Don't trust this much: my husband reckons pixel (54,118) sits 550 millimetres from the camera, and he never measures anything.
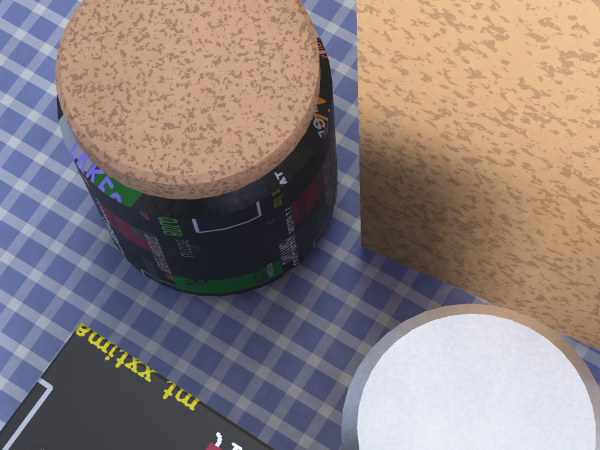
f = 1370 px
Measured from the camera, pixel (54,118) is 507 millimetres away.
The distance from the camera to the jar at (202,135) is 393 millimetres.
